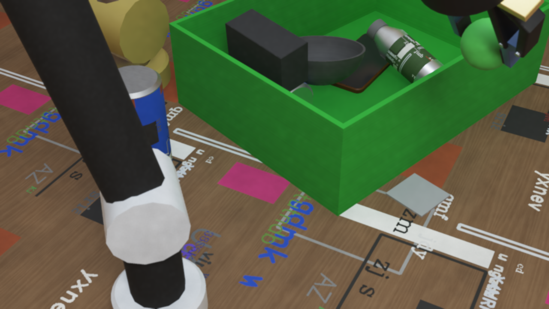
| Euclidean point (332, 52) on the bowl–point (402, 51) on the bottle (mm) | 95 |
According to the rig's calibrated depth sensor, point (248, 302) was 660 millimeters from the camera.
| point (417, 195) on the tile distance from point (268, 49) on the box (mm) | 241 |
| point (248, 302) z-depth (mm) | 660 |
